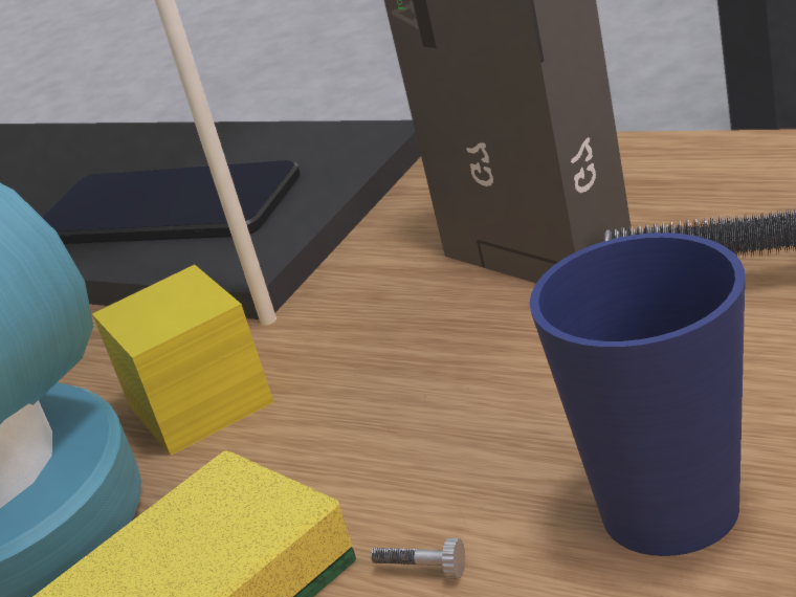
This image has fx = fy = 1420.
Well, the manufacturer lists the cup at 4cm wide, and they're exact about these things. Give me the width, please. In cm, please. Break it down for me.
Actual size ≈ 4.0 cm (your figure)
So the width is 4.0 cm.
